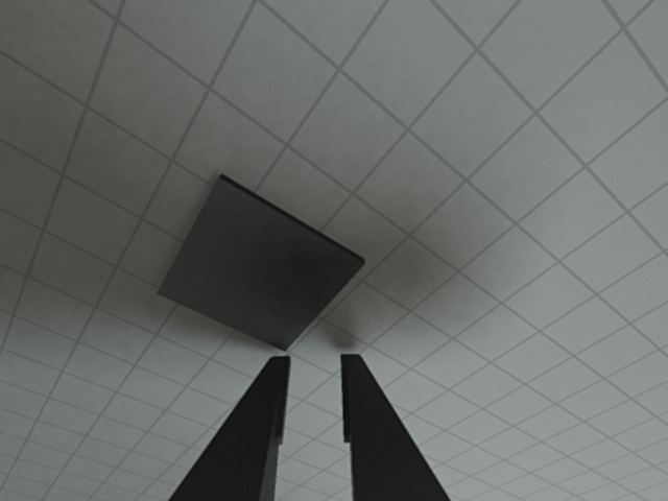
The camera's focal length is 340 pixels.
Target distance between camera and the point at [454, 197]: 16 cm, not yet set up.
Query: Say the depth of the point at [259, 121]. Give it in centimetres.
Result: ~8.3 centimetres.
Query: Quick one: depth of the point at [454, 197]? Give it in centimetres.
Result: ~9.4 centimetres.
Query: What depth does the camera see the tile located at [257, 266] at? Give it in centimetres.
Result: ~10.3 centimetres.
